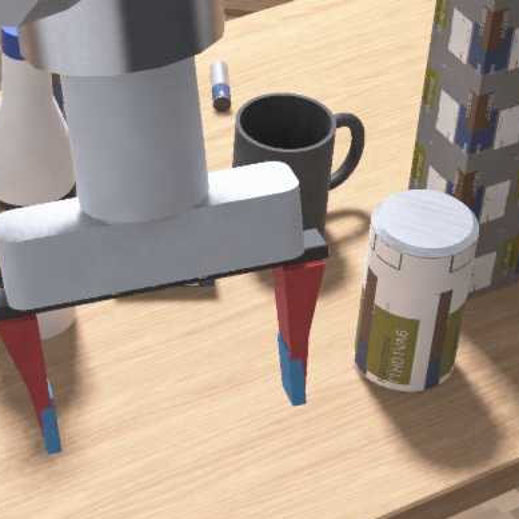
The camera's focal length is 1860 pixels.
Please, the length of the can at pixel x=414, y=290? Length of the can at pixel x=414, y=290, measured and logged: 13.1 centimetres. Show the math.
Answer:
Actual size = 13.1 cm (as stated)
Answer: 13.1 cm
